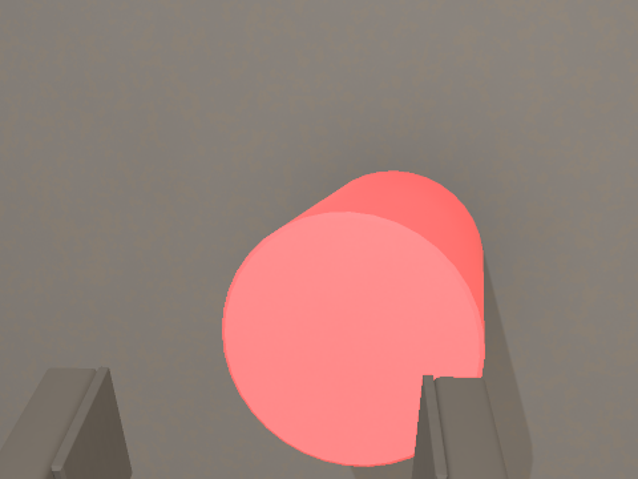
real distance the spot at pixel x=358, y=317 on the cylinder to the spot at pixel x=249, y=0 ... 0.12m.
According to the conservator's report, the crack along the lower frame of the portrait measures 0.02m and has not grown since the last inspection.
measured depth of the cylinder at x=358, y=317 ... 0.14m.
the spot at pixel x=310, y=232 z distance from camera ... 0.13m.
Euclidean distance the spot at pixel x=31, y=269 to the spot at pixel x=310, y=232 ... 0.15m.
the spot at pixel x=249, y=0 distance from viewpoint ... 0.2m.
